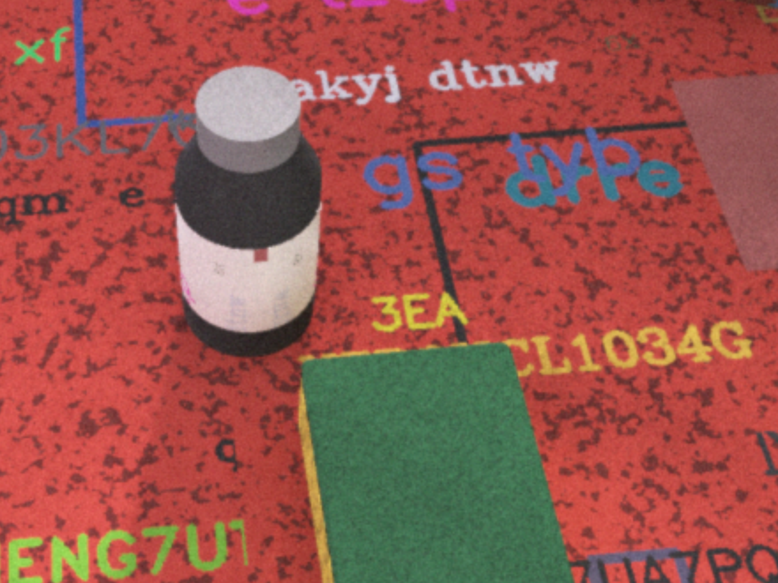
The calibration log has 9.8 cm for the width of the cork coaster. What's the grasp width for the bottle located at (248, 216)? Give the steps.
Depth ≈ 40.8 cm
Edges: (177, 212), (319, 212)
Apparent size = 319 − 177 = 142 px
Focal length ≈ 1360 px
Real size = depth × apparent size ÷ focal length = 40.8 × 142 ÷ 1360 = 4.3 cm
